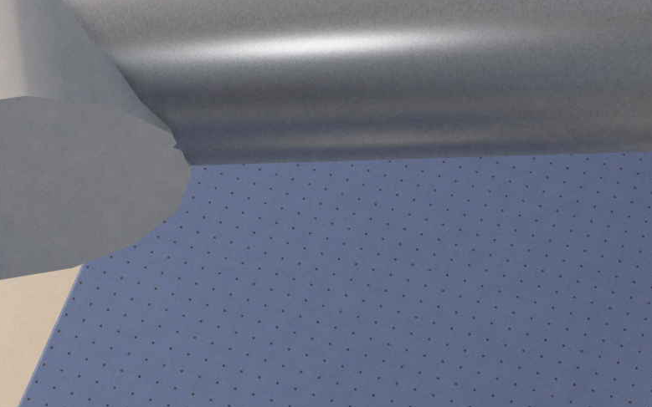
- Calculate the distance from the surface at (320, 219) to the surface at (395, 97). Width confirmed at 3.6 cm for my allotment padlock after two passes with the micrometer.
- 41.5 cm
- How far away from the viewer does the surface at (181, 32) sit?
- 30.1 cm
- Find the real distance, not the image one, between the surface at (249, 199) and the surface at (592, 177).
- 21.7 cm
